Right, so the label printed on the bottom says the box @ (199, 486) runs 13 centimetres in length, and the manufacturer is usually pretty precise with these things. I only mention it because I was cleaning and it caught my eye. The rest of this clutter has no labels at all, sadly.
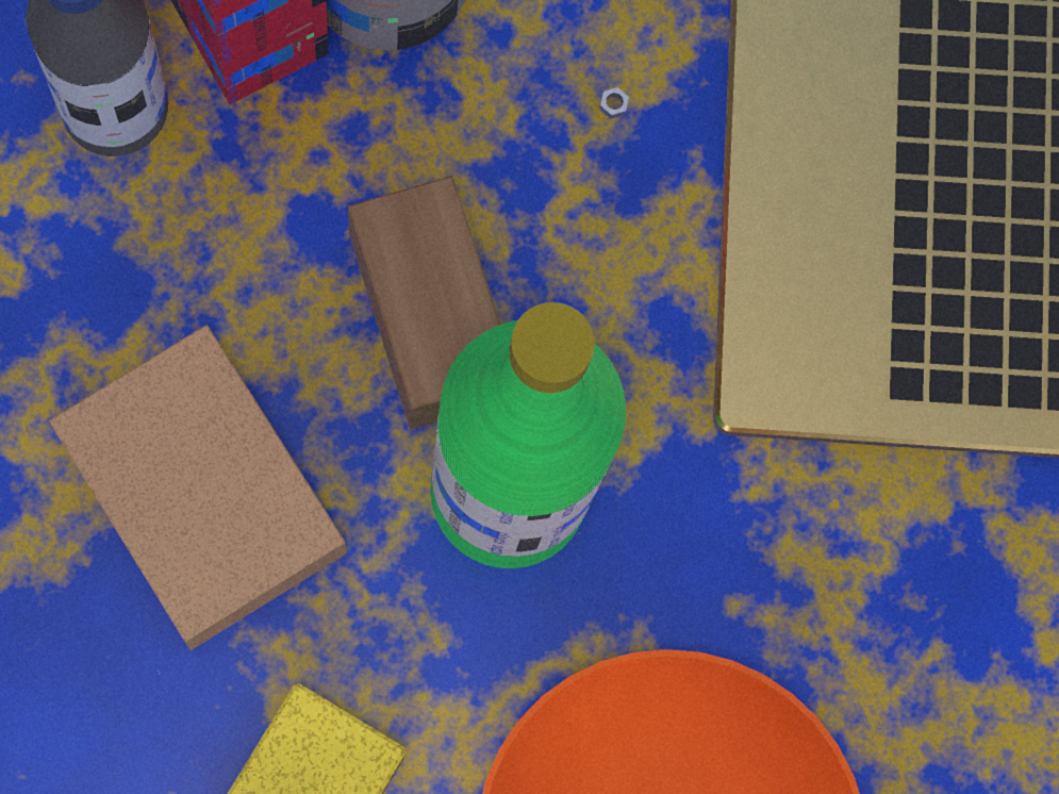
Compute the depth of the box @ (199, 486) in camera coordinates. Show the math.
True size ≈ 13.0 cm (given)
Edges: (129, 372), (270, 599)
Size in pixels = √((270 - 129)² + (599 - 372)²) = 267 px
Focal length ≈ 2430 px
Distance = focal length × true size / size in pixels = 2430 × 13.0 / 267 = 118.3 cm
